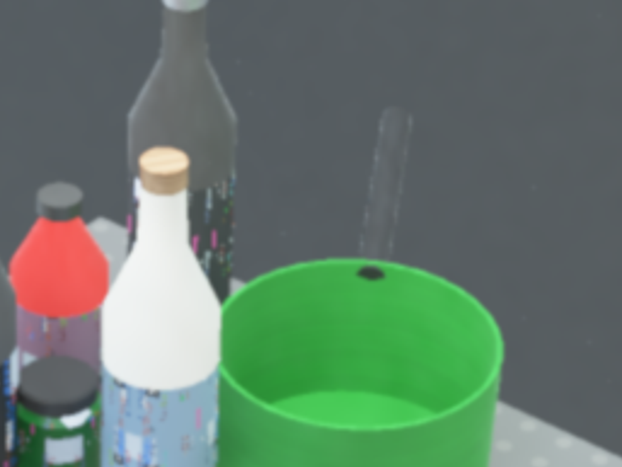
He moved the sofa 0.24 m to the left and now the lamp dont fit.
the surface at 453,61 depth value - 4.34 m
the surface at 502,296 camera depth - 3.89 m
